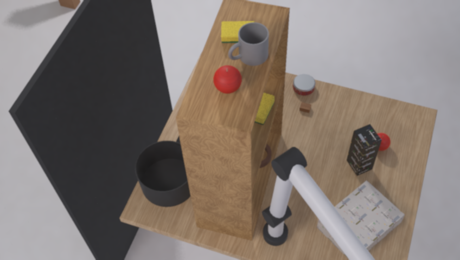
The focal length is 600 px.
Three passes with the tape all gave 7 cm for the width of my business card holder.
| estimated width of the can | 8 cm |
